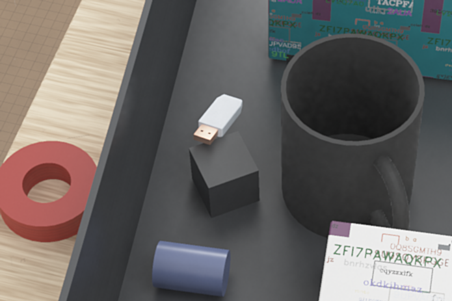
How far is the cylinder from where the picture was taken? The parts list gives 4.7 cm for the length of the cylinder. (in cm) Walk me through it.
True size ~ 4.7 cm (given)
Endpoints: (154, 263), (228, 273)
Size in the image = sqrt((228 - 154)**2 + (273 - 263)**2) = 75 px
Focal length ~ 1380 px
Depth = focal length * true size / size in the image = 1380 * 4.7 / 75 = 86.5 cm
